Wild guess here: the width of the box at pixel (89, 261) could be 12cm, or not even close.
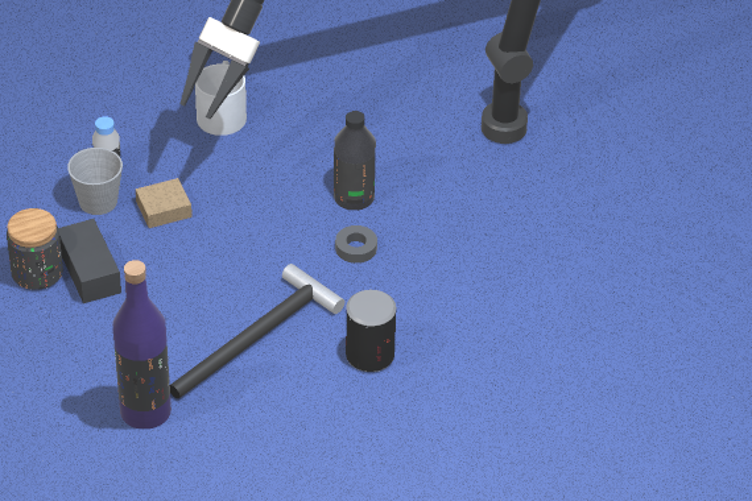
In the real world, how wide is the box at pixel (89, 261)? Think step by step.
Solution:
Distance from the camera ≈ 379.8 cm
Endpoints: (69, 270), (108, 251)
Apparent size = √((108 − 69)² + (270 − 251)²) = 43 px
Focal length ≈ 2460 px
True size = distance from the camera × apparent size / focal length = 379.8 × 43 / 2460 = 6.6 cm
